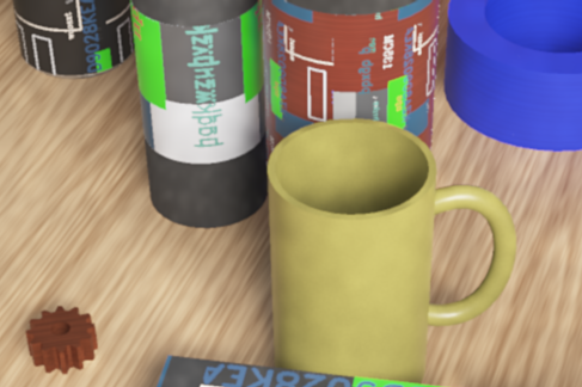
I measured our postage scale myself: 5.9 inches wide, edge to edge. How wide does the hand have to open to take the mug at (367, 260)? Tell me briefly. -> It's about 4.1 inches across.
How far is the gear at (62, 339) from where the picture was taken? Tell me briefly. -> 26.2 inches from the camera.
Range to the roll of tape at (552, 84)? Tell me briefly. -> I'd say 30.2 inches.
